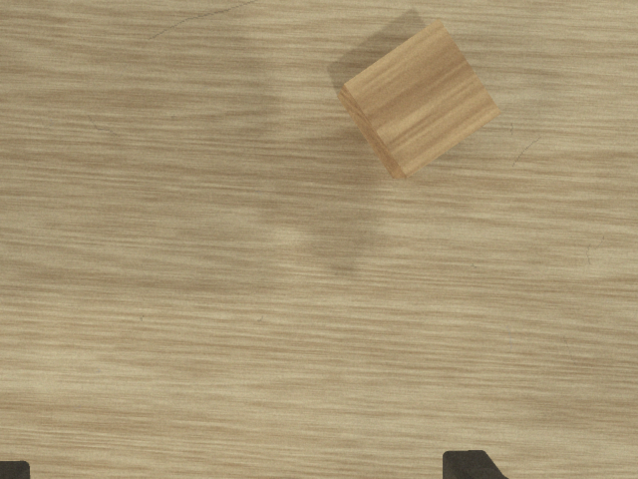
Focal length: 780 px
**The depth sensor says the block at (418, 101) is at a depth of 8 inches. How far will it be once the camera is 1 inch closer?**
7 inches

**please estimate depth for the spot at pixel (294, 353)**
9.3 inches

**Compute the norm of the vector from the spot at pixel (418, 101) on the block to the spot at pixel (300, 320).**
3 inches

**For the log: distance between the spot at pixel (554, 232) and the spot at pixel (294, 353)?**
3.4 inches

